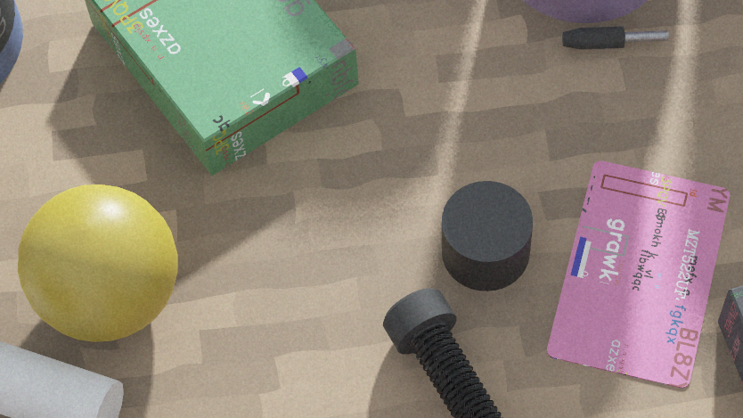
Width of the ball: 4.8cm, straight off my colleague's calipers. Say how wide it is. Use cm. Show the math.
Real span = 4.8 cm (your figure)
So the width is 4.8 cm.
